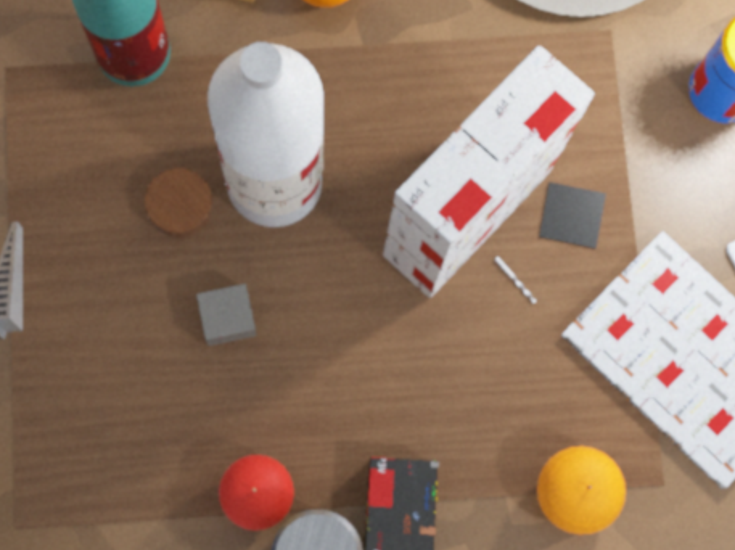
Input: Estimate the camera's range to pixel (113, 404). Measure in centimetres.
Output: 128.9
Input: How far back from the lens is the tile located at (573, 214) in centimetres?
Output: 133.6
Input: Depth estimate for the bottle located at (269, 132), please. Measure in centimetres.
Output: 108.4
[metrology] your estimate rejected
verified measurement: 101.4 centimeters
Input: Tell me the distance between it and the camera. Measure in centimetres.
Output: 101.4
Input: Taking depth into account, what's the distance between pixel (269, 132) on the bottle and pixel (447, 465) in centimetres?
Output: 34.8
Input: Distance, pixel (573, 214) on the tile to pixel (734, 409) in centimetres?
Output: 21
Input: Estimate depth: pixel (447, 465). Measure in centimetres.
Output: 120.5
